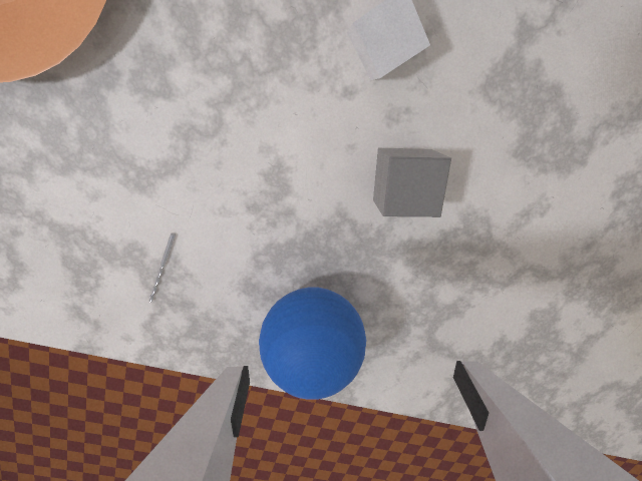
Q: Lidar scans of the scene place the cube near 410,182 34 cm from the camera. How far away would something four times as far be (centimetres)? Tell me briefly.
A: It works out to 136 cm.
